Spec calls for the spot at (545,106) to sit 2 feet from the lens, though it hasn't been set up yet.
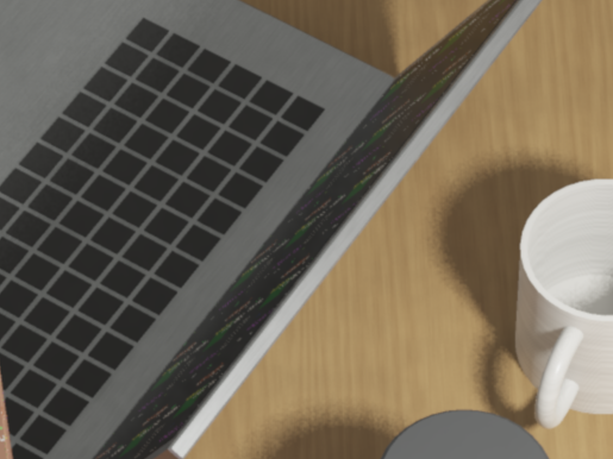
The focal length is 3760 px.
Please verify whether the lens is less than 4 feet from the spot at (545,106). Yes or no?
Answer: No.
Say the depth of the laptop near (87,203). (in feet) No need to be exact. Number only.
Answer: 6
